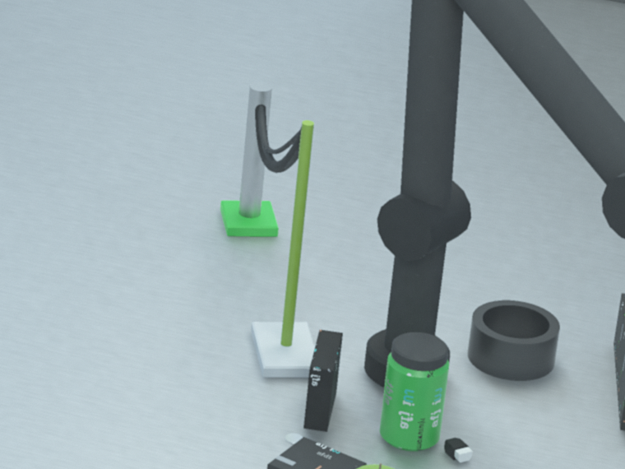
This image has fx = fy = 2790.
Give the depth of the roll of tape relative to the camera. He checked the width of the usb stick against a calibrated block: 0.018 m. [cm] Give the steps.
Physical span ≈ 9.8 cm
Opposite edges: (469, 334), (556, 346)
Span in pixels = sqrt((556 - 469)^2 + (346 - 334)^2) = 88 px
Distance from the camera = focal length * physical span / span in pixels = 2790 * 9.8 / 88 = 310.7 cm
